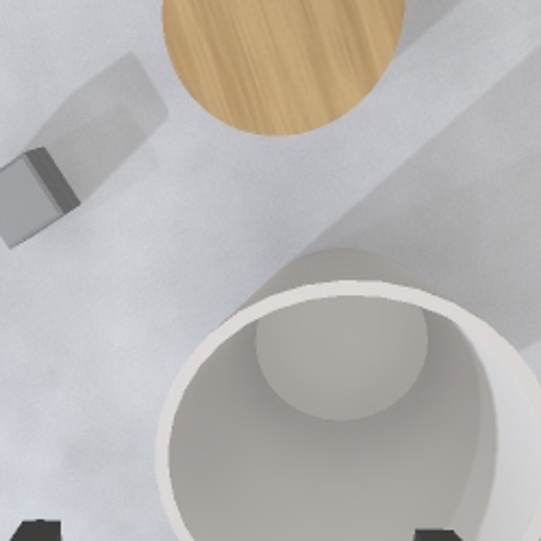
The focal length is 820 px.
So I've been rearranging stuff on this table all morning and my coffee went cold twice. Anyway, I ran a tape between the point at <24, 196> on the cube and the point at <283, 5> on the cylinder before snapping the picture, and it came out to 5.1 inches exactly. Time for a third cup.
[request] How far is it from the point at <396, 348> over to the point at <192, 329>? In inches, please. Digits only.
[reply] 3.5
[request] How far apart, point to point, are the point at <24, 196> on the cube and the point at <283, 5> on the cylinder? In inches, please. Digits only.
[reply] 5.1
